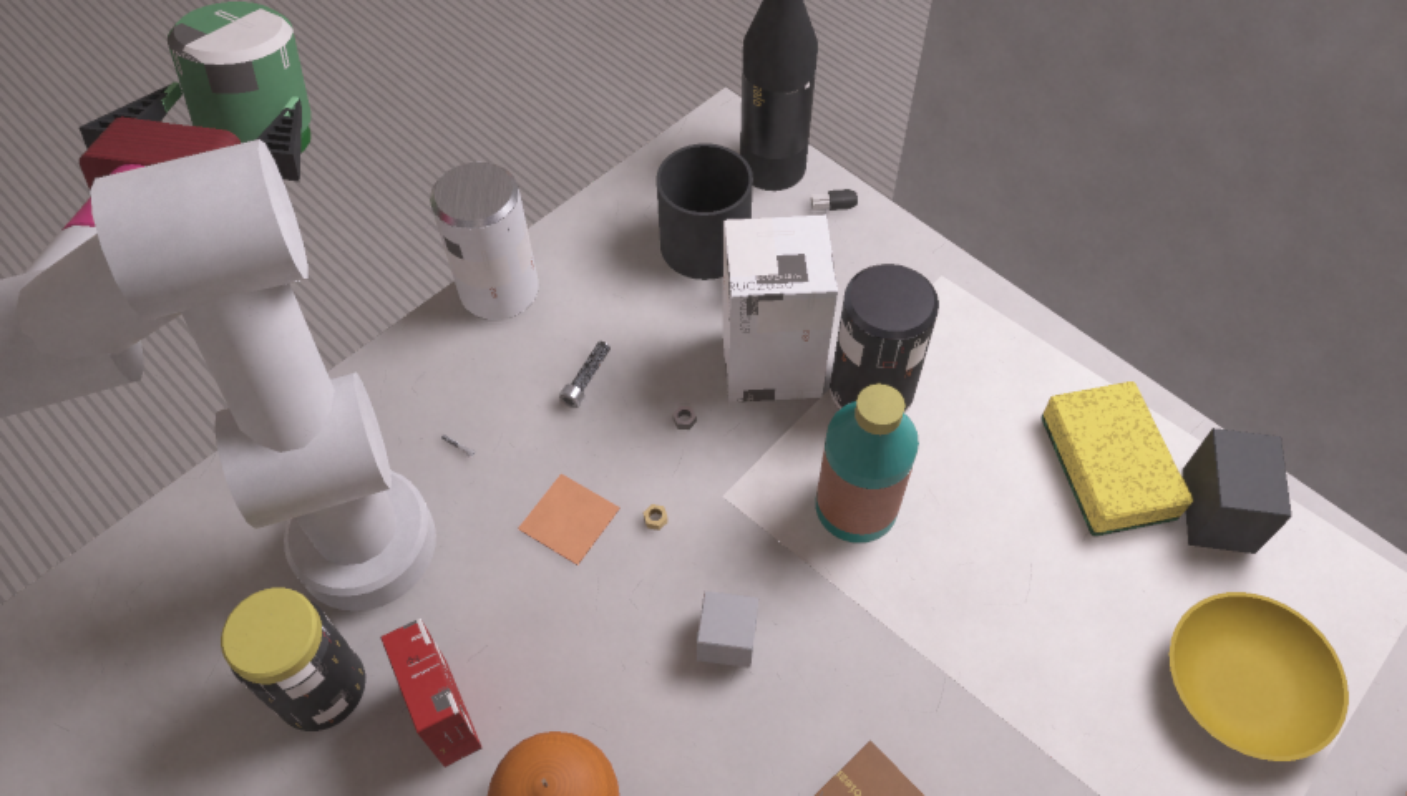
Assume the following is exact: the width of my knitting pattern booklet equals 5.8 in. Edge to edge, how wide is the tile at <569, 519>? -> Approximately 2.1 in
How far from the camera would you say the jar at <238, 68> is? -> Approximately 31.2 in
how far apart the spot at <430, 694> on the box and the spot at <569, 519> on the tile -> Approximately 7.3 in
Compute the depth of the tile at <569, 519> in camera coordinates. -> Approximately 32.5 in
